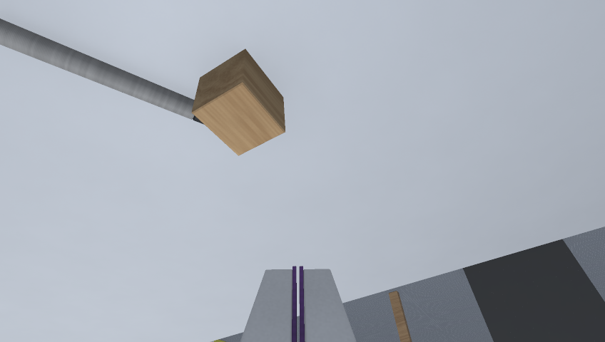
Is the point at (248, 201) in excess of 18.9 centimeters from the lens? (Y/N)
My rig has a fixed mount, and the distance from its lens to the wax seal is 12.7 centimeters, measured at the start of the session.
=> Y
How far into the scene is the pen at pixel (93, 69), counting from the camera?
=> 16.6 centimeters
